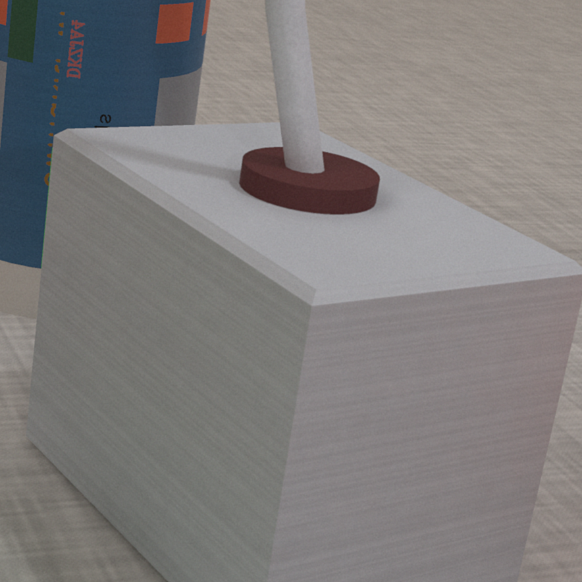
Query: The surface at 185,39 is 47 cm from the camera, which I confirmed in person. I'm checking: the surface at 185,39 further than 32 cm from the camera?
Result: Yes
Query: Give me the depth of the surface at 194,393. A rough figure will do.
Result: 33 cm
